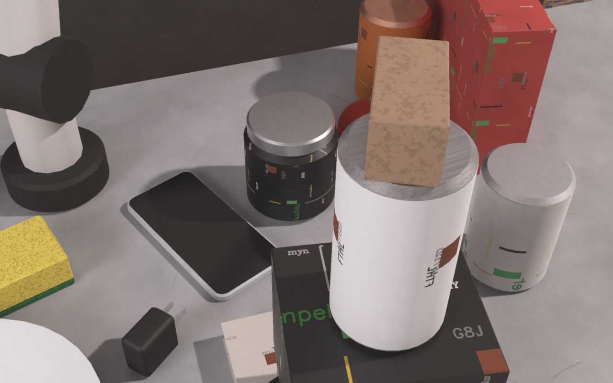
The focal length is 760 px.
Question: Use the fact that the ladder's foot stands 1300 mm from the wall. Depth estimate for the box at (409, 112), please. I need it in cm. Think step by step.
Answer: True size ≈ 3.3 cm
Opposite edges: (370, 107), (449, 114)
Apparent size = √((449 - 370)² + (114 - 107)²) = 79 px
Depth = focal length · true size / apparent size = 760 · 3.3 / 79 = 31.7 cm
